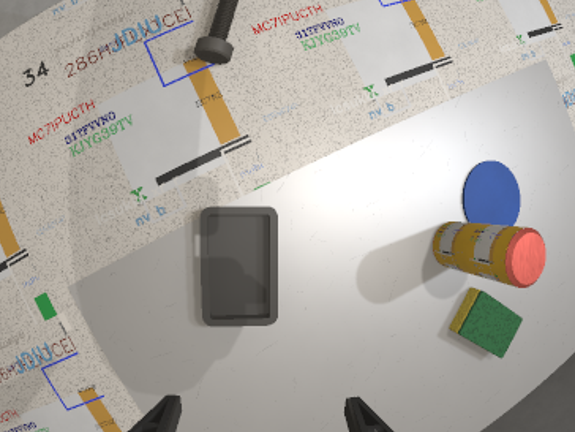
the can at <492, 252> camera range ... 30 centimetres.
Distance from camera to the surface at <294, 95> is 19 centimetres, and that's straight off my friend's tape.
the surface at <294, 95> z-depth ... 19 centimetres.
